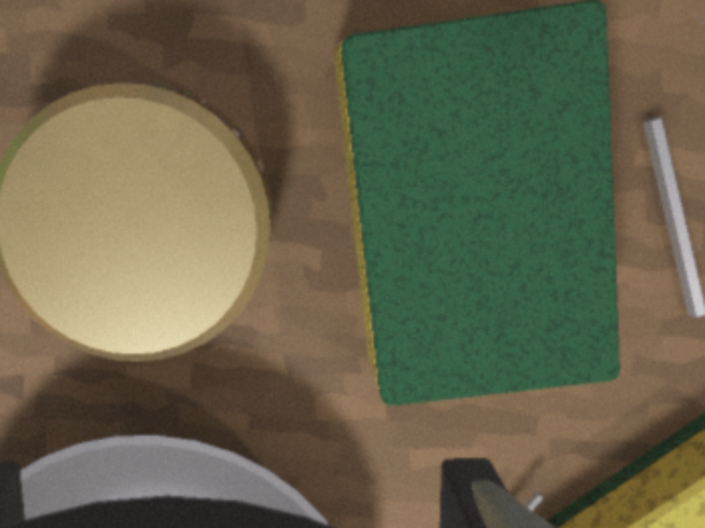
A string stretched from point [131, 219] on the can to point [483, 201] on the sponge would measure 10.2 centimetres.
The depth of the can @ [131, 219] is 20.7 centimetres.
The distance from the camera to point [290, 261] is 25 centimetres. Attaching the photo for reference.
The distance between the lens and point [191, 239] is 21 centimetres.
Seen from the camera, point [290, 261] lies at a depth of 25 centimetres.
